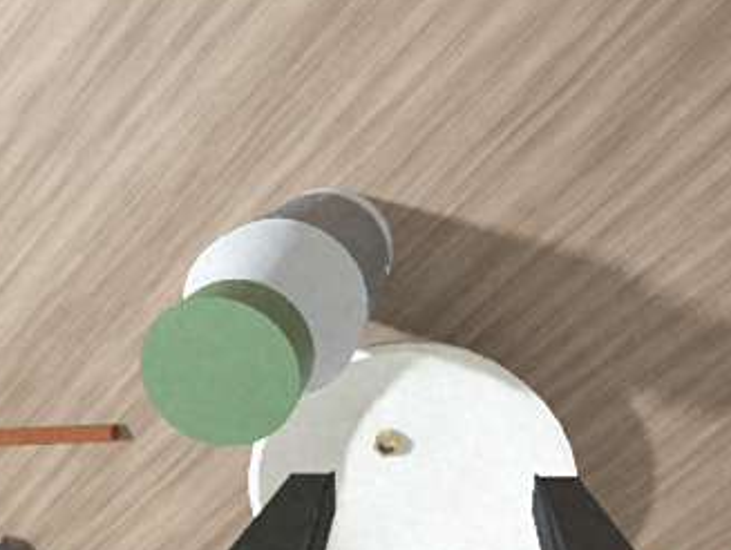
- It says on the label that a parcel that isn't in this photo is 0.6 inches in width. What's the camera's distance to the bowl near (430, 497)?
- 9.7 inches.
